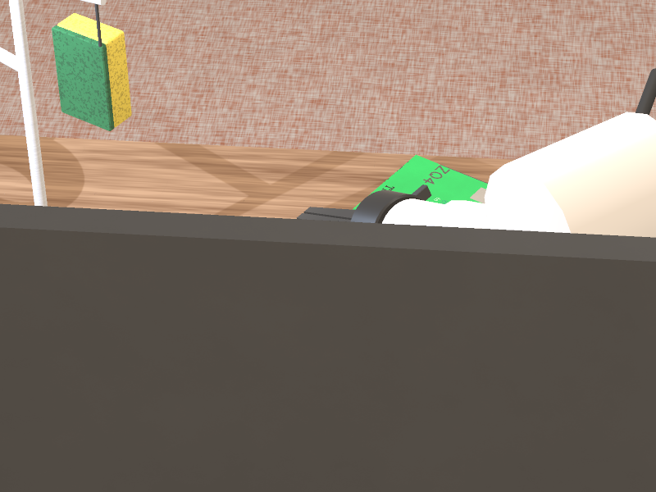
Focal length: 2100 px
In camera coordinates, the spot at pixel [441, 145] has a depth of 3273 millimeters.
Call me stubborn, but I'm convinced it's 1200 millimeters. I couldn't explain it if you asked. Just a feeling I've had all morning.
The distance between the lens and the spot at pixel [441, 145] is 3273 millimeters.
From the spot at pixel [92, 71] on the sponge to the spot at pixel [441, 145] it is 1569 millimeters.
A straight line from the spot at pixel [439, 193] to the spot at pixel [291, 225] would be 981 millimeters long.
